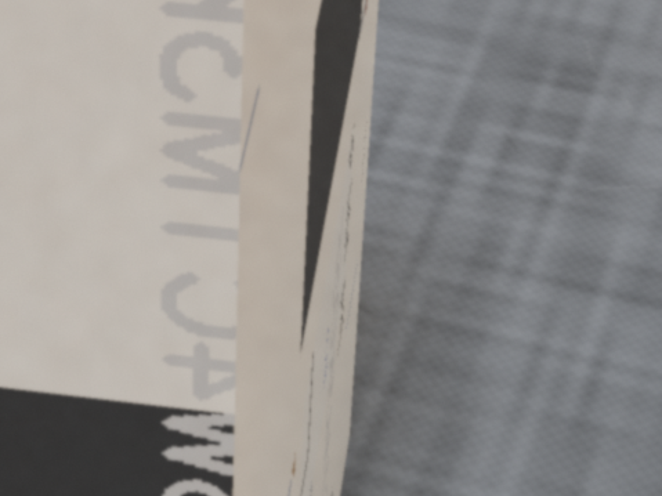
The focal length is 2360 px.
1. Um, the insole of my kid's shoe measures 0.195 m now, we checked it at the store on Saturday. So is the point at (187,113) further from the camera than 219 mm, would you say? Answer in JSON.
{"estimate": false}
